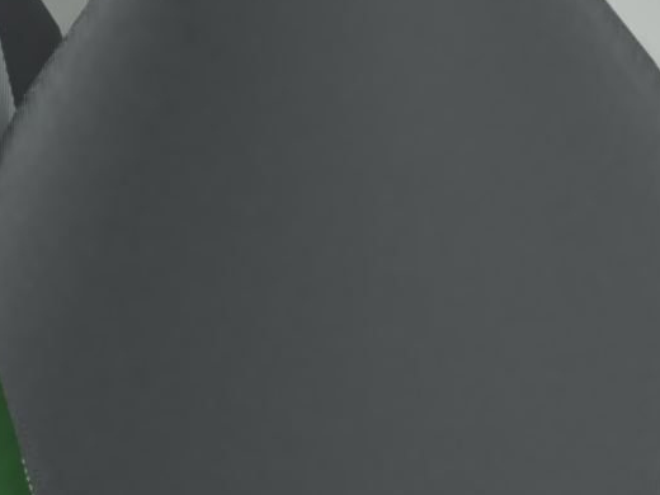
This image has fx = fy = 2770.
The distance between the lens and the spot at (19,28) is 17.8 inches.
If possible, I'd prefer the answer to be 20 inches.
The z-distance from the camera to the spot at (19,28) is 17.8 inches.
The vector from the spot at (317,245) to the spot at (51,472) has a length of 2.1 inches.
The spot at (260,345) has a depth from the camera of 9.7 inches.
